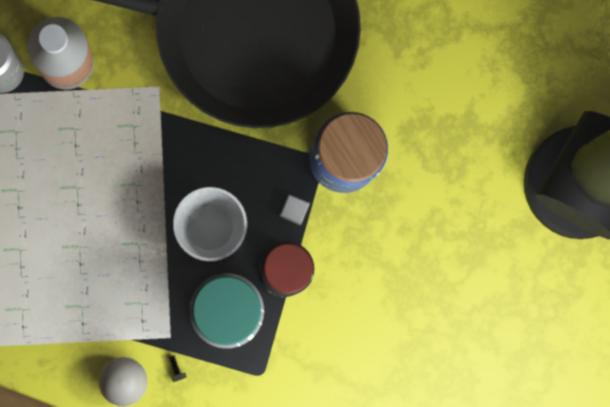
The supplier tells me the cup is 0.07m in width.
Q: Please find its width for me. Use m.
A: 0.07m, going by the figure you gave.
